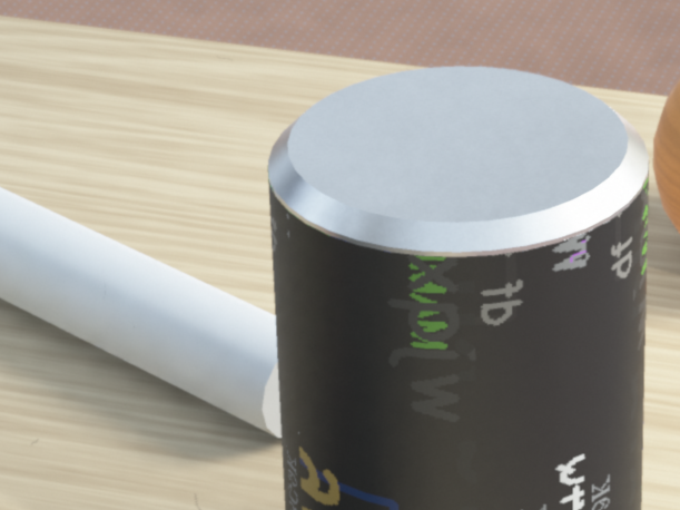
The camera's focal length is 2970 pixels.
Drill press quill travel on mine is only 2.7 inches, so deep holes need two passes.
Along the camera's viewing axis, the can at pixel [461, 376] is 22 inches out.
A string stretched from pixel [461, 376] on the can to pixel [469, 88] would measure 2.7 inches.
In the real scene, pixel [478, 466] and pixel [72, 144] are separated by 11.1 inches, point to point.
